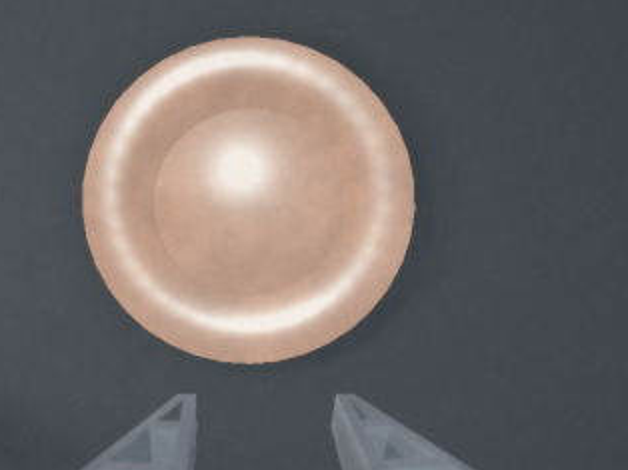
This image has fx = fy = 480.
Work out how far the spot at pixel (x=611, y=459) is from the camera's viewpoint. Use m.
0.508
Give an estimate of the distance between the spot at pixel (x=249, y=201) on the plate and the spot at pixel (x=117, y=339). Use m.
0.167
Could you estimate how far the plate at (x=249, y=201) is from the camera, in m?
0.377
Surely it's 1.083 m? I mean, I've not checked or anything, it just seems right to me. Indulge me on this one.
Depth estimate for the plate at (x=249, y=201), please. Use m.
0.377
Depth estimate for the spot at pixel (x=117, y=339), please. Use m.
0.382
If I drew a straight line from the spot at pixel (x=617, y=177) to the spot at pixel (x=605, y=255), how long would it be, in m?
0.082
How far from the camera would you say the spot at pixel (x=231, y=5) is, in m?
0.352
